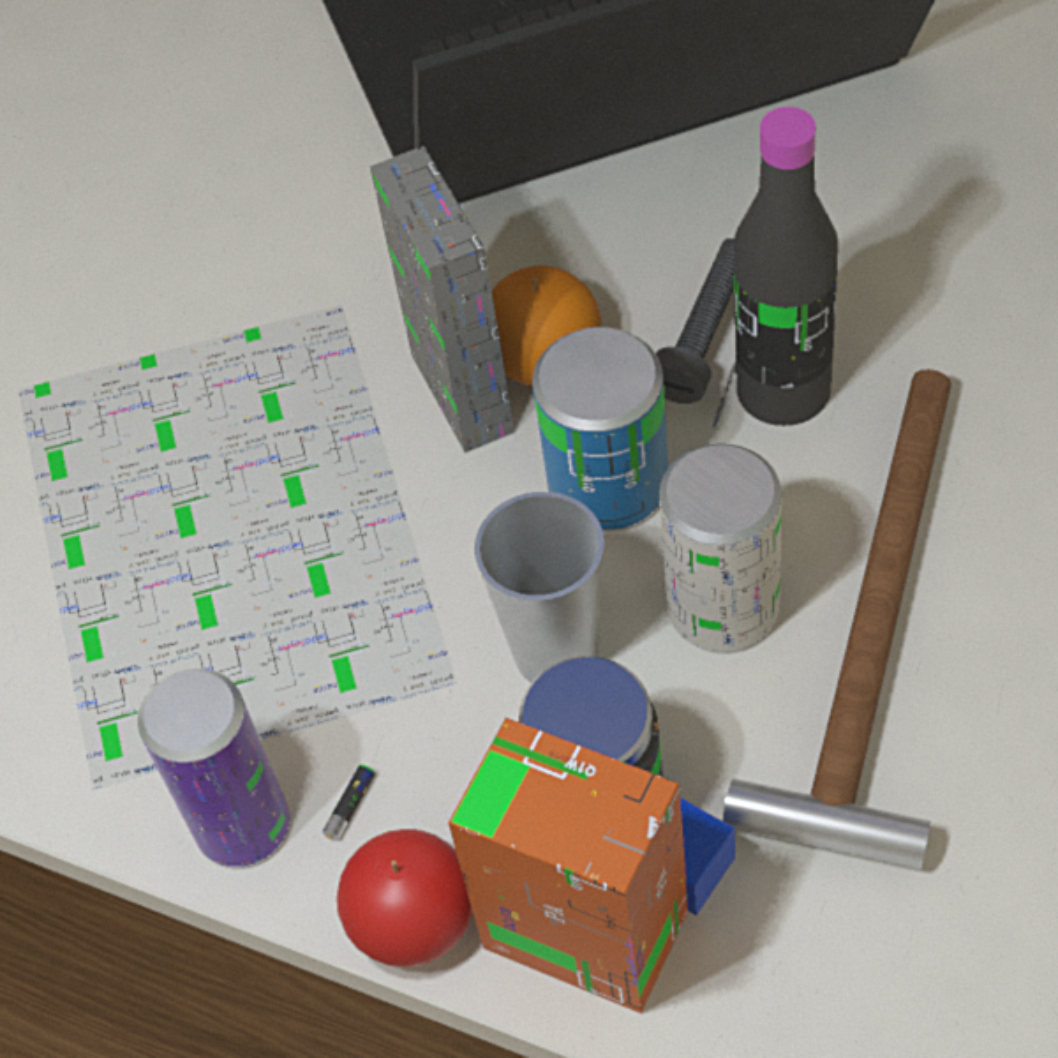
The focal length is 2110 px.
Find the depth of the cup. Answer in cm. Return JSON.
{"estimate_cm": 118.9}
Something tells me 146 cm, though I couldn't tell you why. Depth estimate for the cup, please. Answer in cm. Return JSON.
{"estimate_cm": 118.9}
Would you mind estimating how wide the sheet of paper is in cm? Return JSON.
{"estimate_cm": 20.9}
